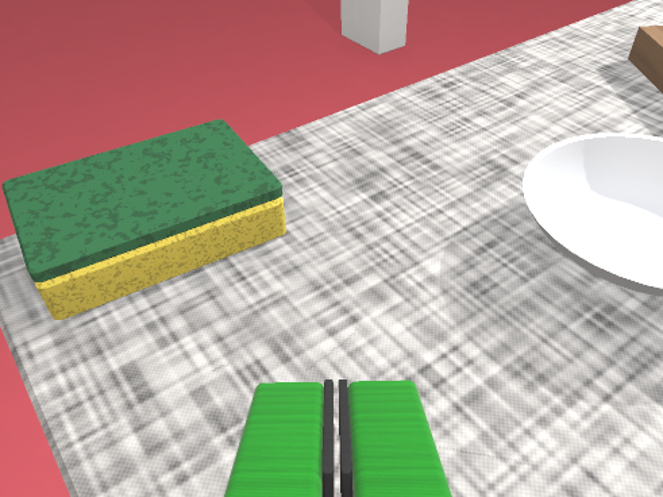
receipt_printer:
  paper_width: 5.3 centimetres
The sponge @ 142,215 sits 19.7 centimetres from the camera.
